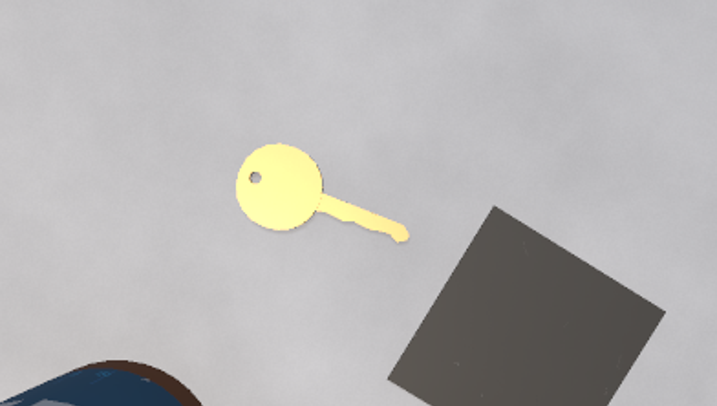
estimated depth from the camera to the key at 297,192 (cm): 26.8
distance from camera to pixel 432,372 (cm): 26.5
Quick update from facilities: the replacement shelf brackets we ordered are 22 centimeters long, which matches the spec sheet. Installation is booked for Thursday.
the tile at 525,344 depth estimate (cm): 26.4
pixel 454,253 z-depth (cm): 26.8
